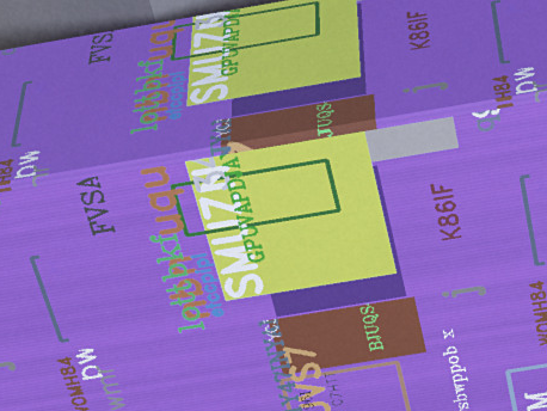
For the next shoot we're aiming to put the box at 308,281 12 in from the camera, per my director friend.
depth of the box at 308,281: 9.2 in
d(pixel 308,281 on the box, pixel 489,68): 1.3 in
